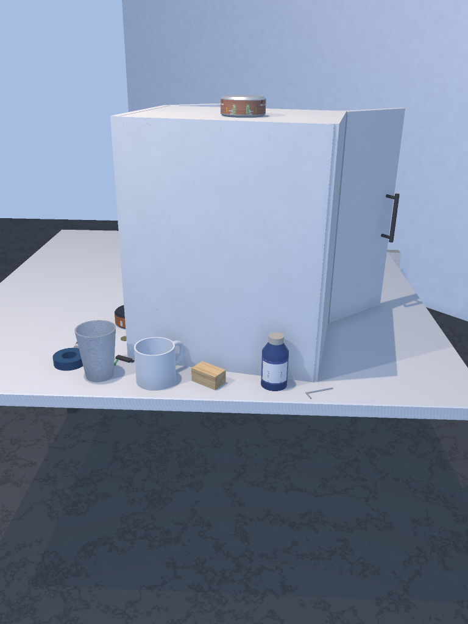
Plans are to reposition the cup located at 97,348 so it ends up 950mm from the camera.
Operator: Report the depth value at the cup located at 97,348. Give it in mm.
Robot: roughly 1096mm
